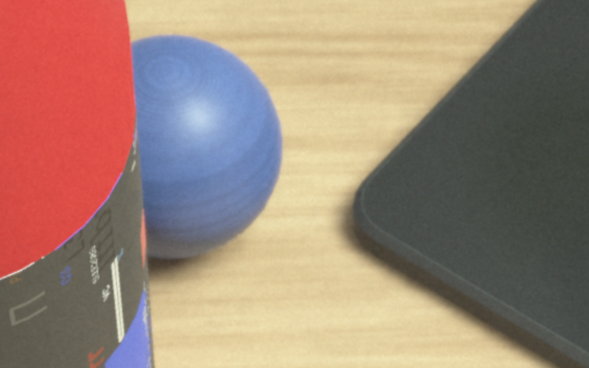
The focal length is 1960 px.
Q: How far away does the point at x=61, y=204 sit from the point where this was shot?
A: I'd say 258 millimetres.
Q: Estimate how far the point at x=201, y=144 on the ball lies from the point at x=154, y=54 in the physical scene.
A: roughly 20 millimetres
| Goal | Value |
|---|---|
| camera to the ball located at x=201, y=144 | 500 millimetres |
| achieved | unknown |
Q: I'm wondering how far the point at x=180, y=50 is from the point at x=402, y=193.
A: They're about 55 millimetres apart.
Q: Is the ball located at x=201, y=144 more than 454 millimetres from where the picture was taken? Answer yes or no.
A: no
